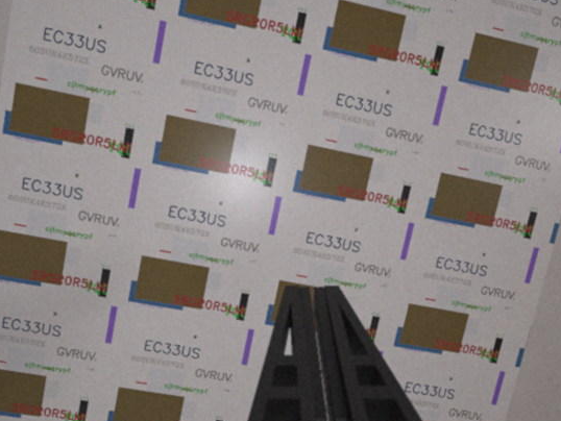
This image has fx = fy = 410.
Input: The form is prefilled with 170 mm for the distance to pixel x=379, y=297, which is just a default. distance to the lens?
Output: 160 mm
